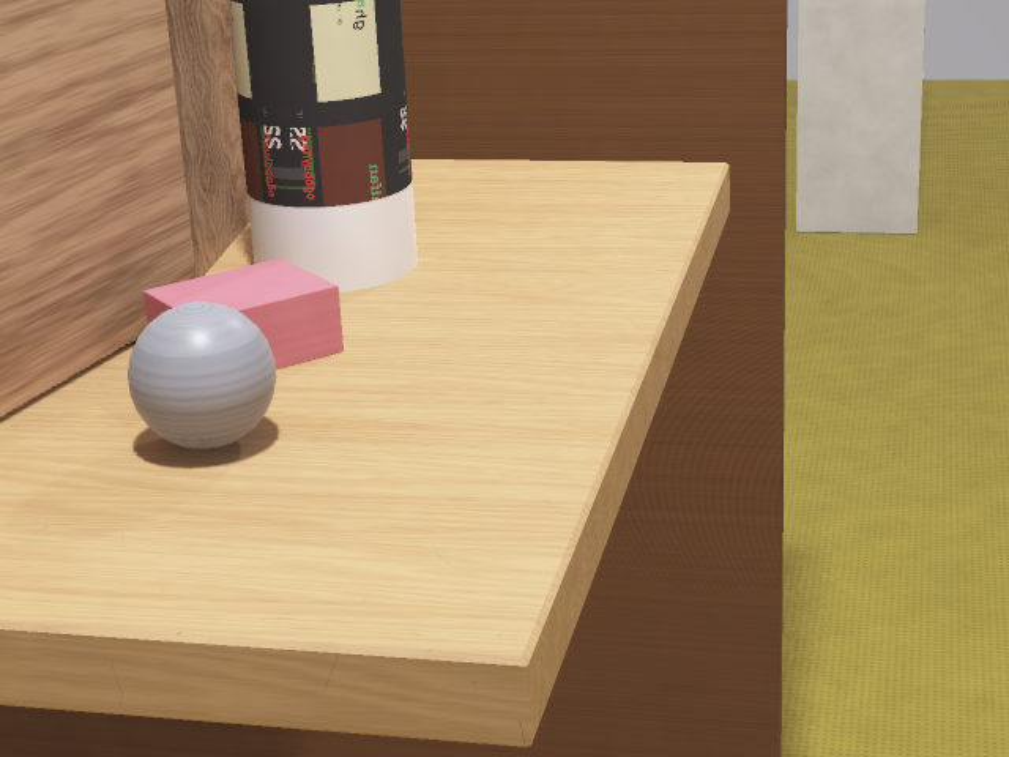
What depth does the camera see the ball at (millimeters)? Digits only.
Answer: 649
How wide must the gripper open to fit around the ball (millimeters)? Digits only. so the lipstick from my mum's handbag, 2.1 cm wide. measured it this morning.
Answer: 51
